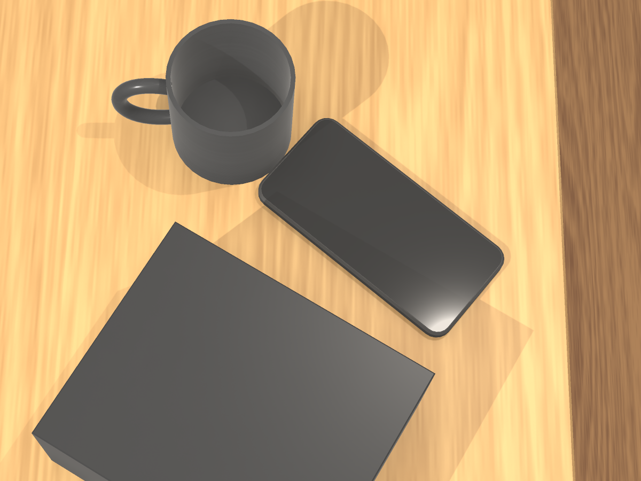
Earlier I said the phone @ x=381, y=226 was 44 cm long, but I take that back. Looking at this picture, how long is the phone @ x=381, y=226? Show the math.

Distance: about 90.3 cm
Edges: (288, 151), (474, 300)
Size in the image = sqrt((474 - 288)^2 + (300 - 151)^2) = 238 px
Focal length: about 1370 px
True size = distance * size in the image / focal length = 90.3 * 238 / 1370 = 15.7 cm
